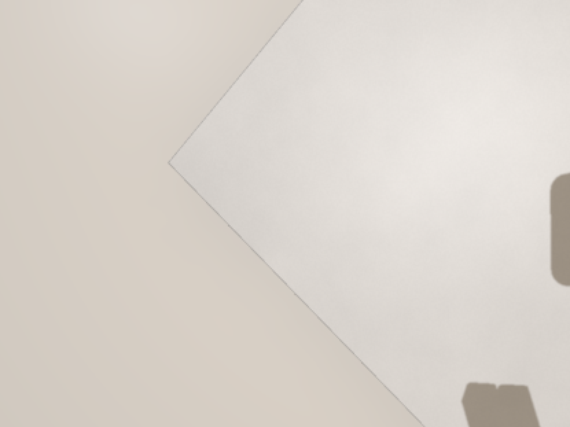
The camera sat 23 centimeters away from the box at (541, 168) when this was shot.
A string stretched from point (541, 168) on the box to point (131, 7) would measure 18.8 centimeters.
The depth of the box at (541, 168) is 23 centimeters.
